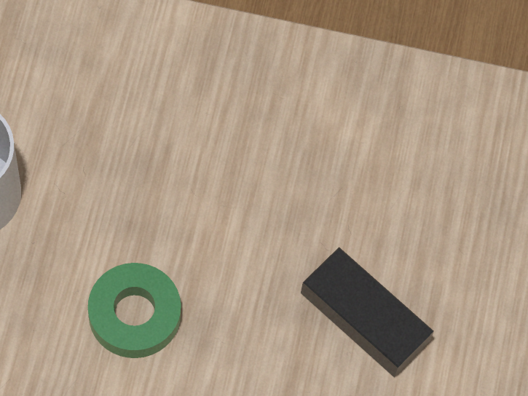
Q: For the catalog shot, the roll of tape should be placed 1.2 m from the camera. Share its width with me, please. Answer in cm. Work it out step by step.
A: Distance from the camera ≈ 152.1 cm
Endpoints: (88, 310), (180, 310)
Apparent span = 180 − 88 = 92 px
Focal length ≈ 1970 px
Physical span = distance from the camera × apparent span ÷ focal length = 152.1 × 92 ÷ 1970 = 7.1 cm
